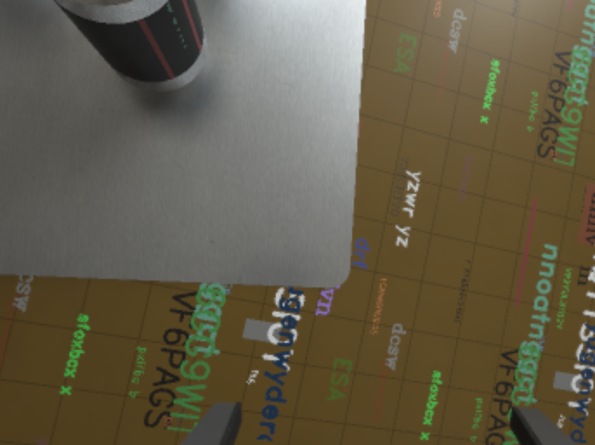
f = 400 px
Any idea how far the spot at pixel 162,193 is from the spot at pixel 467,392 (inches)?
9.9 in
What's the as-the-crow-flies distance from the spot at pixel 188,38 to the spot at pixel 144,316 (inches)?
6.5 in
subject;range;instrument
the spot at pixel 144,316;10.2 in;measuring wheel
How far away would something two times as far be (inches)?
20.4 in
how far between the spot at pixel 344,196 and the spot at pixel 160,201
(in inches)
4.7 in
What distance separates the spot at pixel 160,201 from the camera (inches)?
10.4 in
